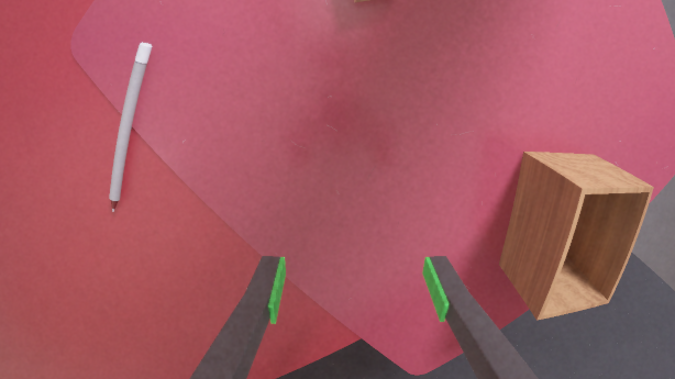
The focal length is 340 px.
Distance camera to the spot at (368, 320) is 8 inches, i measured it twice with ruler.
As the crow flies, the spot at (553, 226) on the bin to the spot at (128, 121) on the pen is 8 inches.
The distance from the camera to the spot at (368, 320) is 8 inches.
